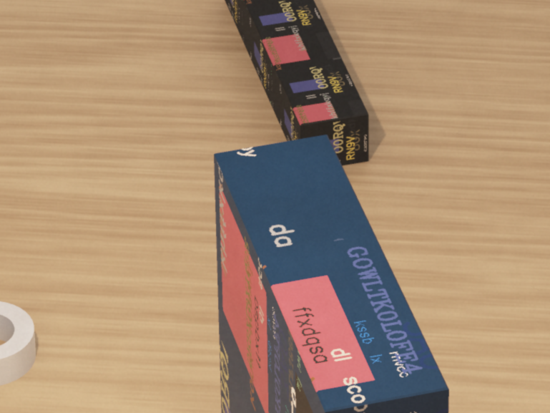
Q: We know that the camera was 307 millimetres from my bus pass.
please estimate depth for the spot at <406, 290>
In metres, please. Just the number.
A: 2.03
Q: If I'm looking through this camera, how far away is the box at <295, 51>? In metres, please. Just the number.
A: 2.17
